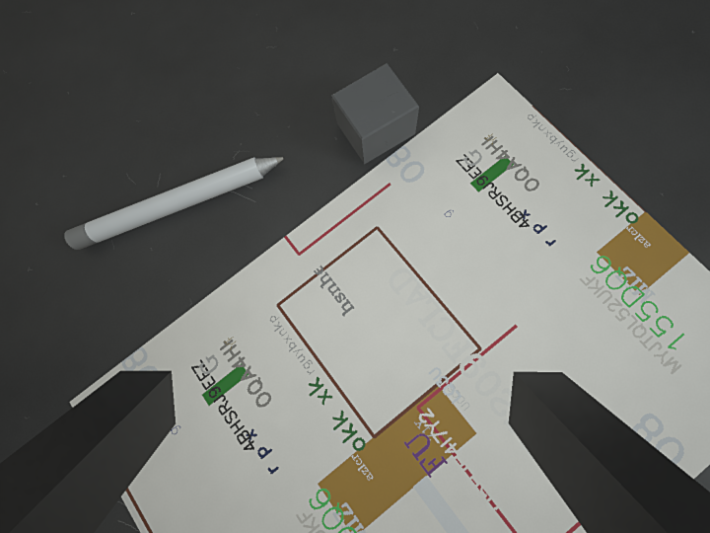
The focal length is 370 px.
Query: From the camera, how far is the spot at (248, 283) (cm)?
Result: 20.2 cm
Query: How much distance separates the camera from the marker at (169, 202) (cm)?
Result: 20.4 cm
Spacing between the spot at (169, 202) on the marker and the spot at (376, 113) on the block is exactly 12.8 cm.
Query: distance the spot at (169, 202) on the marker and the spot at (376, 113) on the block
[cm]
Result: 12.8 cm
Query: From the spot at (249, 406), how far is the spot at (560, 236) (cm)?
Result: 19.3 cm
